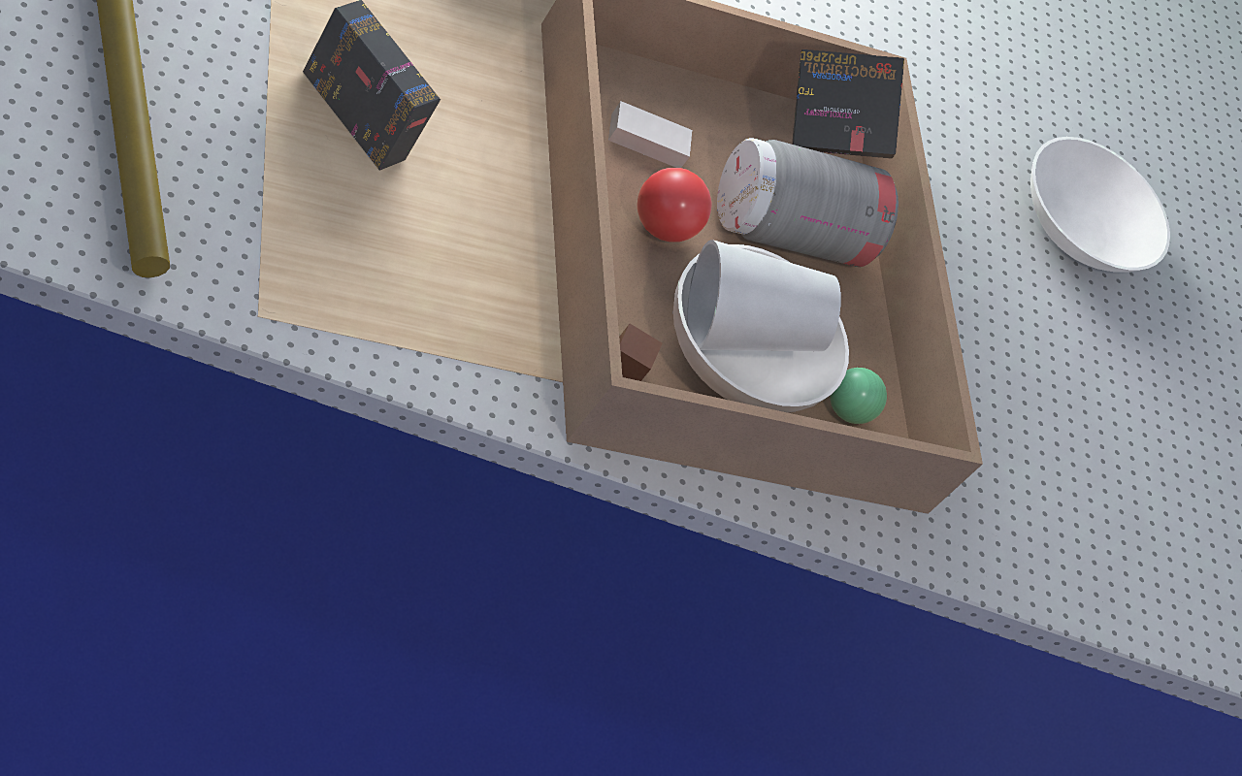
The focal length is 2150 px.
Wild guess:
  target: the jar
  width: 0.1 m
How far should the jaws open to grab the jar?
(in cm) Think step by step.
Distance from the camera ≈ 166.6 cm
Edges: (795, 250), (820, 152)
Apparent size = √((820 − 795)² + (250 − 152)²) = 101 px
Real size = distance from the camera × apparent size ÷ focal length = 166.6 × 101 ÷ 2150 = 7.8 cm
